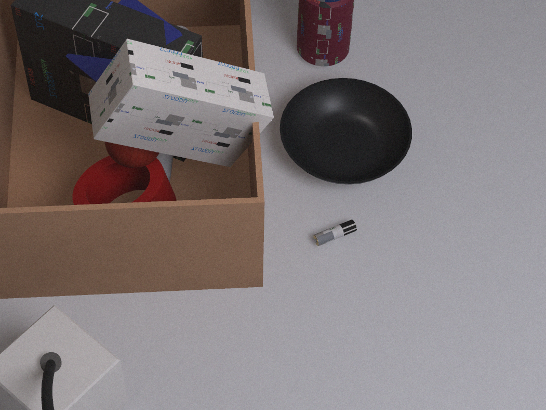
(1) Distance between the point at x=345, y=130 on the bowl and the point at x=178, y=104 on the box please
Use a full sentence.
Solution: Going straight from the point at x=345, y=130 on the bowl to the point at x=178, y=104 on the box covers 0.32 m.
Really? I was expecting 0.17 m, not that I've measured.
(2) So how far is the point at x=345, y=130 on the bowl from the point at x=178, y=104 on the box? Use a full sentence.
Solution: A straight line from the point at x=345, y=130 on the bowl to the point at x=178, y=104 on the box would be 0.32 m long.
